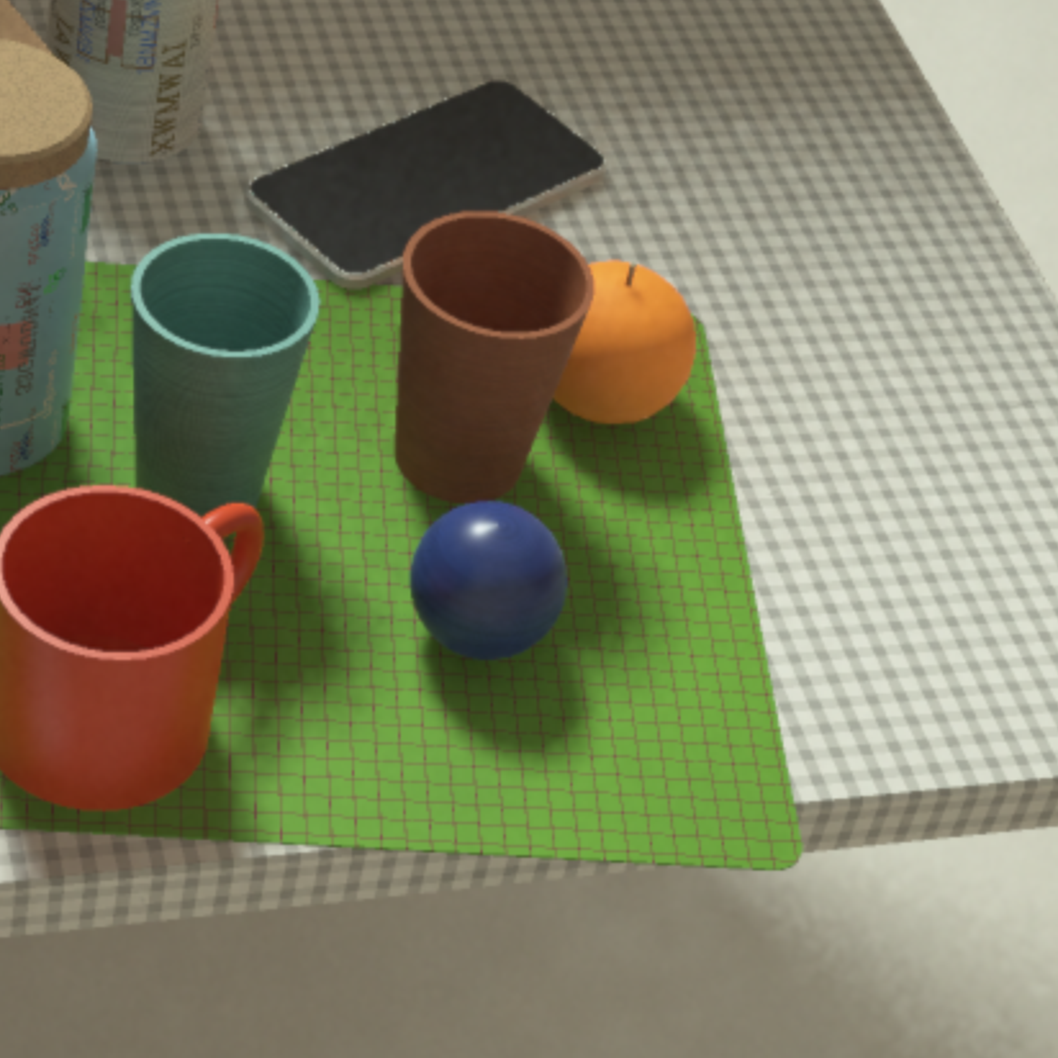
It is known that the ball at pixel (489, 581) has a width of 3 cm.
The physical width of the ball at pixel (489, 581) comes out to 3 cm.
